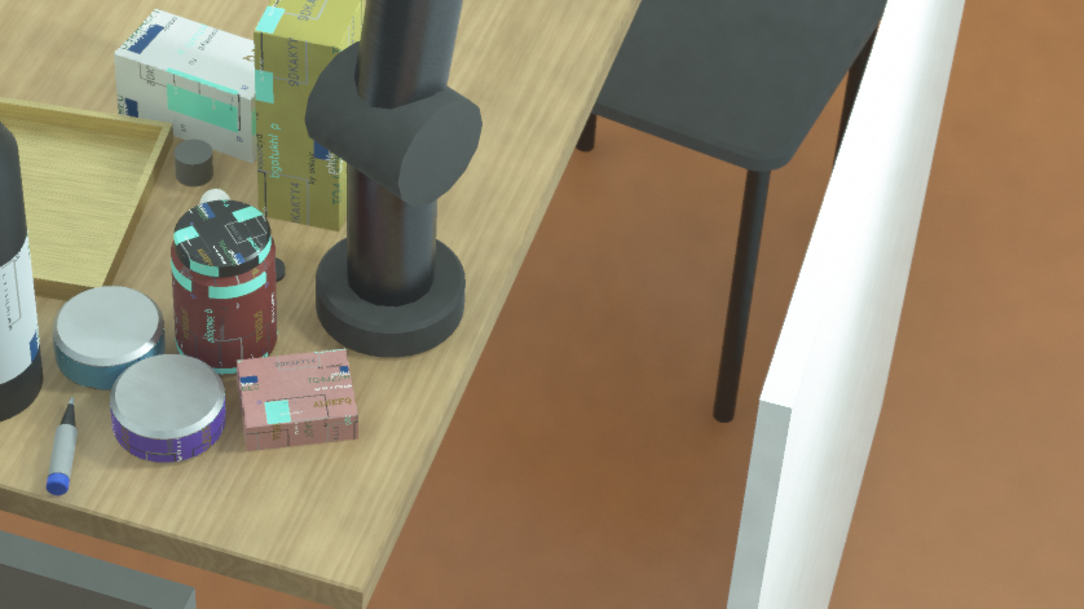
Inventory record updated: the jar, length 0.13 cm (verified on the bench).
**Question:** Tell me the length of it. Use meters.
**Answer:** I think there's been a mix-up: it looks like 0.13 meters, not 0.13 cm.

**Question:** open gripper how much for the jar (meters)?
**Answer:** about 0.08 meters

